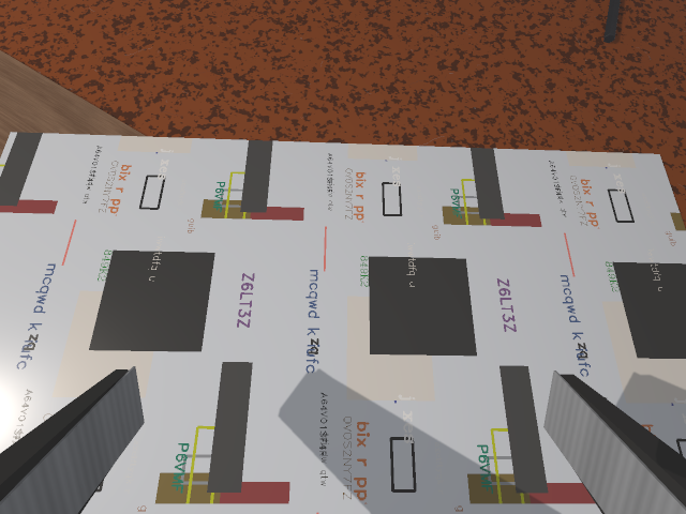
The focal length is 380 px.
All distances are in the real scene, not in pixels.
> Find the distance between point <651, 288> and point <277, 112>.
about 7 inches
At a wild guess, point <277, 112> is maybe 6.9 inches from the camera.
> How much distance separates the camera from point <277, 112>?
about 7.1 inches
